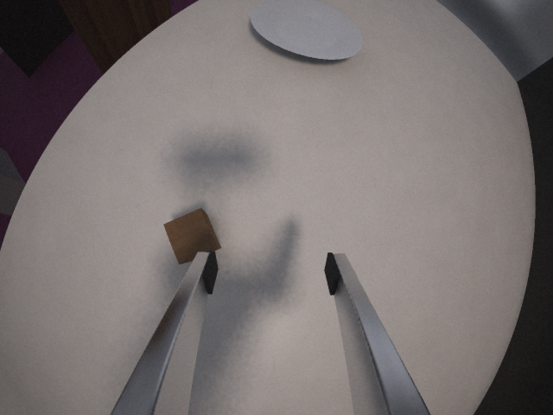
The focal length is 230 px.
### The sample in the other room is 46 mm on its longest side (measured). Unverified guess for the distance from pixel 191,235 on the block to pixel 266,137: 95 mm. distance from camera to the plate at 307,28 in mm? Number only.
236

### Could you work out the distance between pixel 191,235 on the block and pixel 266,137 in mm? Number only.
109

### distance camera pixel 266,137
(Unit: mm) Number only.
202

